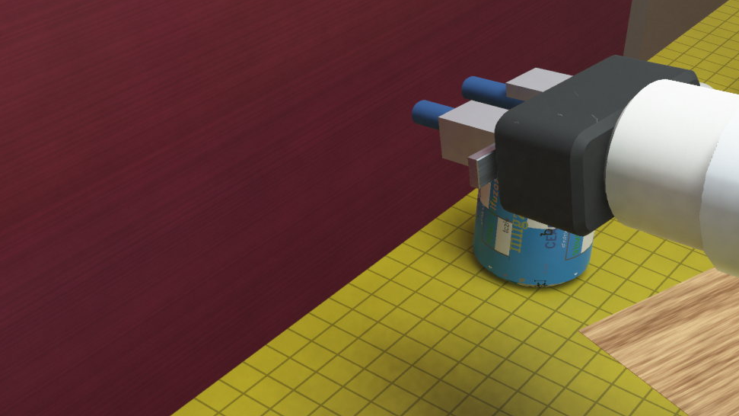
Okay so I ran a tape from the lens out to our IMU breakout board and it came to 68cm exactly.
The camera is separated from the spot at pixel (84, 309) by 74cm.
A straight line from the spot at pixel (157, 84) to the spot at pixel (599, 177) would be 34cm long.
